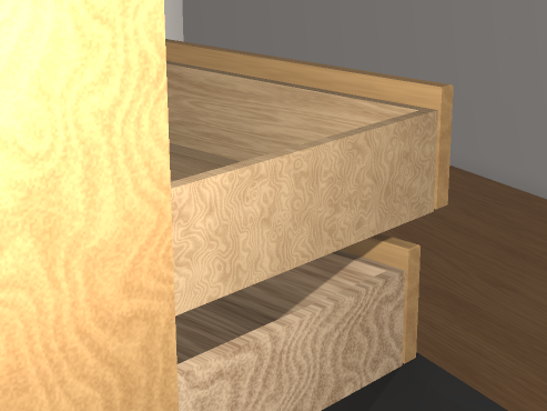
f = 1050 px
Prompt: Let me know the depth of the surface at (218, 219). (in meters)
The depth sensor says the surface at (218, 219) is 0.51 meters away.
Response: 0.51 meters from the camera.

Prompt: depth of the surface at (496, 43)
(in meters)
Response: 3.735 meters.

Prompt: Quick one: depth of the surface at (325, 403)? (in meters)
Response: It's 0.609 meters away.

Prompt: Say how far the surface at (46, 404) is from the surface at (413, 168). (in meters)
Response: Straight line: 0.285 meters.

